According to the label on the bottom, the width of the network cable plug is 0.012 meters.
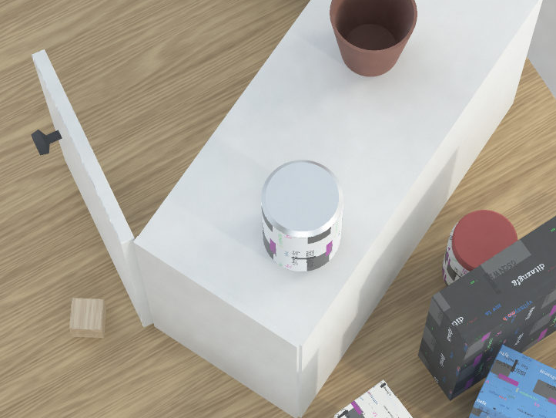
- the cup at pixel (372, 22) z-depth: 1.85 meters
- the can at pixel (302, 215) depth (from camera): 1.67 meters
